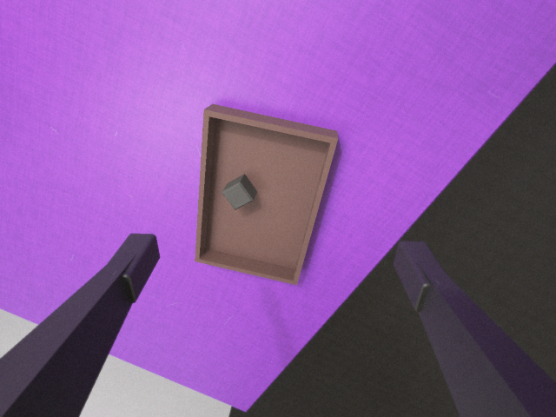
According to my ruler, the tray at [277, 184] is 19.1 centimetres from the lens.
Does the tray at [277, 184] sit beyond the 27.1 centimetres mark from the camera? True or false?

False

